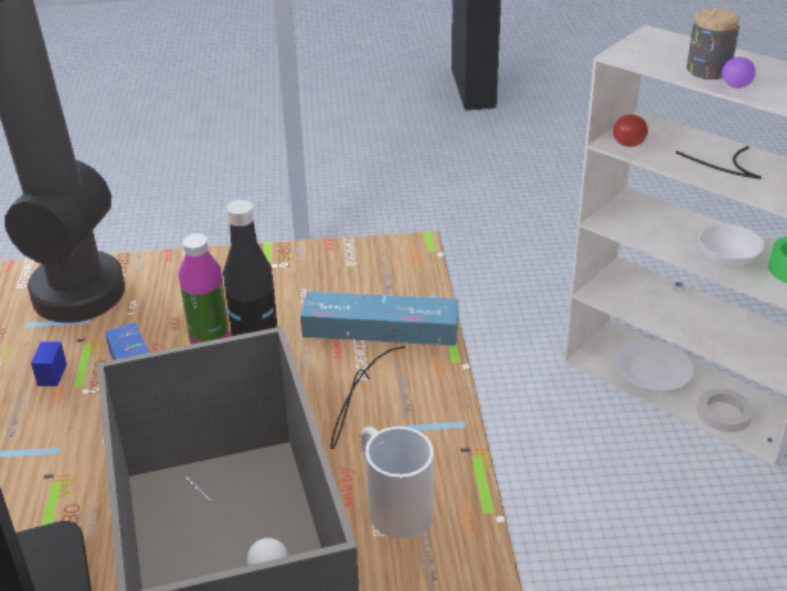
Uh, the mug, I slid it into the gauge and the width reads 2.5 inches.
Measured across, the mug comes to 2.5 inches.
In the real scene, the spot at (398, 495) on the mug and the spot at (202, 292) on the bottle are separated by 14.9 inches, point to point.
